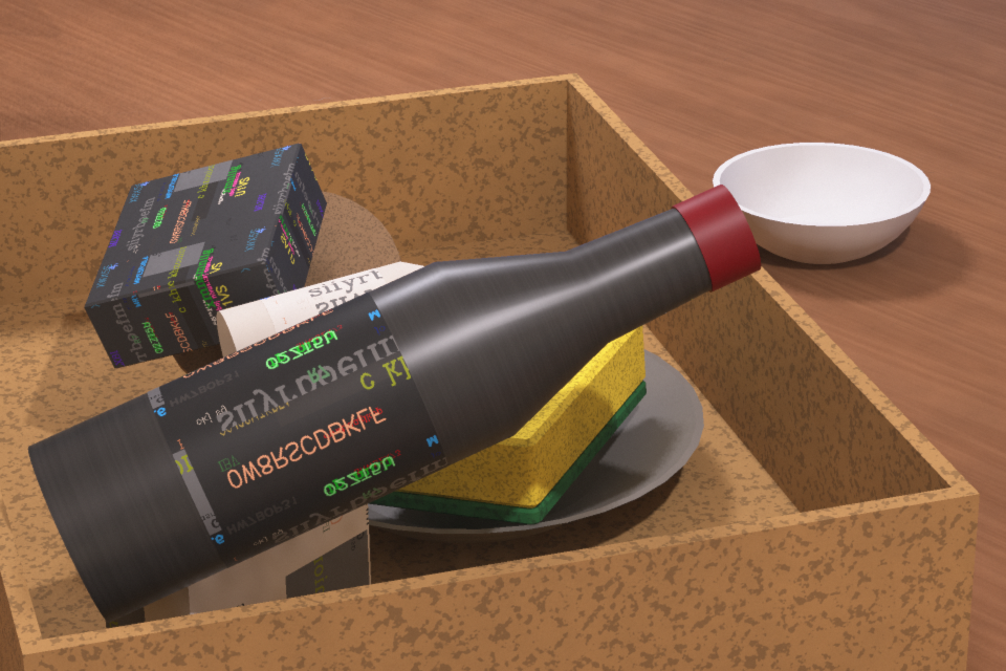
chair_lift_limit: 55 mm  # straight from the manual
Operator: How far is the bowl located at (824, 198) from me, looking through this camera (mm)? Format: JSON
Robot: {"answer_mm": 1220}
